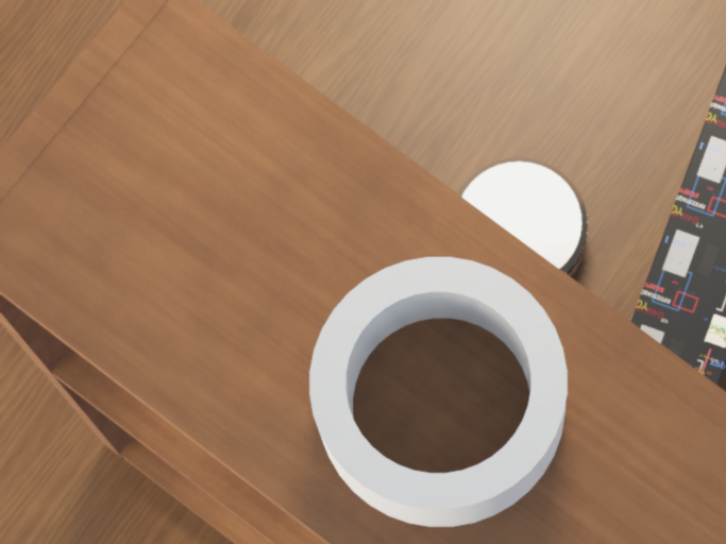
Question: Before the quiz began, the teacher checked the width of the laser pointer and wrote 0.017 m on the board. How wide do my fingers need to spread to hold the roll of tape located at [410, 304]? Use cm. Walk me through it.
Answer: Distance from the camera ≈ 107.7 cm
Edges: (309, 392), (566, 392)
Apparent size = 566 − 309 = 257 px
Focal length ≈ 2640 px
Real size = distance from the camera × apparent size ÷ focal length = 107.7 × 257 ÷ 2640 = 10.5 cm
